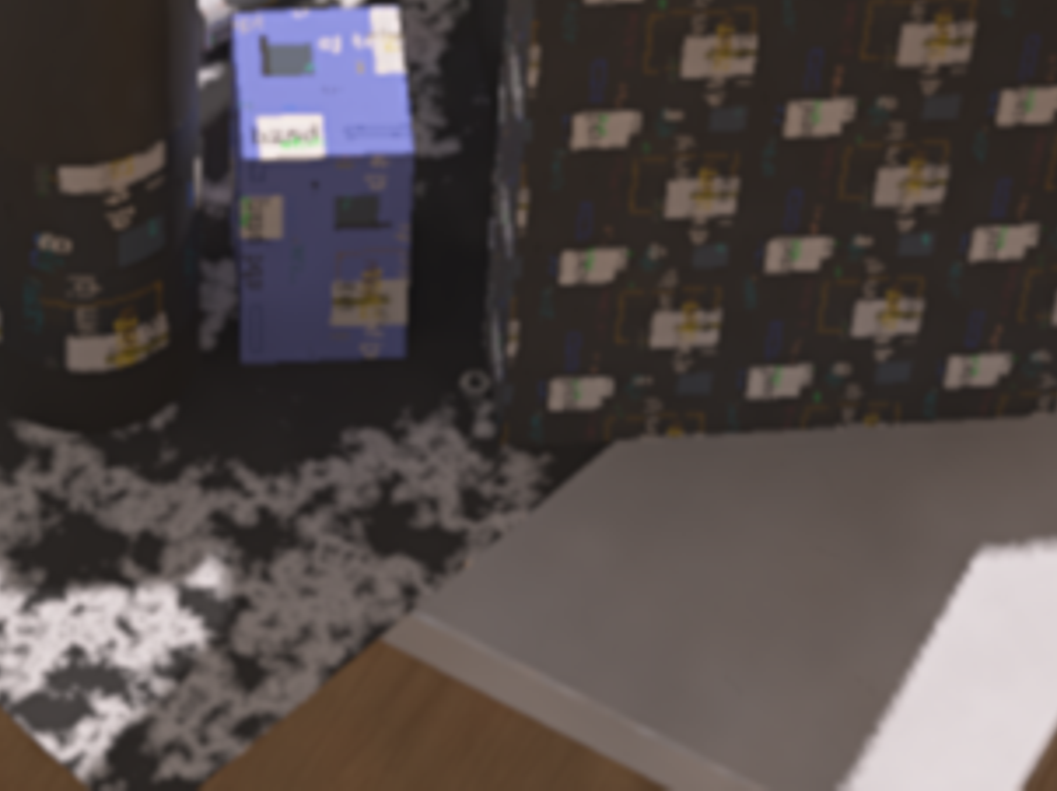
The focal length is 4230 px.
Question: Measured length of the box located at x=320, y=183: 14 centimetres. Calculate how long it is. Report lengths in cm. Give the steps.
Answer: Actual span = 14.0 cm (given)
There's nothing to calculate: the length is 14.0 cm.
